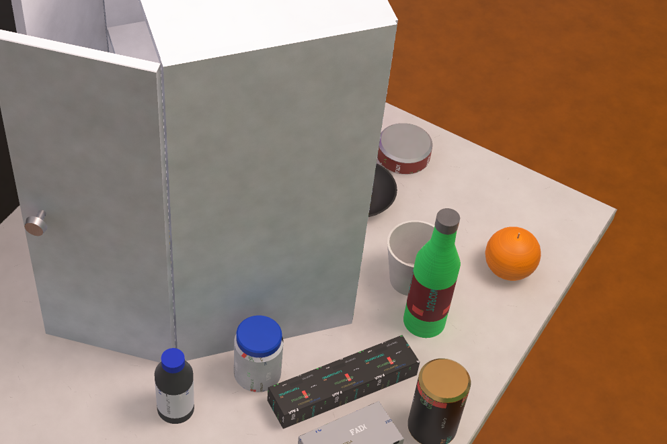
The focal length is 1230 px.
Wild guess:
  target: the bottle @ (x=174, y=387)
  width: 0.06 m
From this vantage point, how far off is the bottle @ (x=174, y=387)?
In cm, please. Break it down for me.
Physical size ≈ 4.8 cm
Edge pixels: (155, 386), (193, 385)
Size in pixels = √((193 - 155)² + (386 - 385)²) = 38 px
Distance = focal length · physical size / size in pixels = 1230 · 4.8 / 38 = 155.4 cm
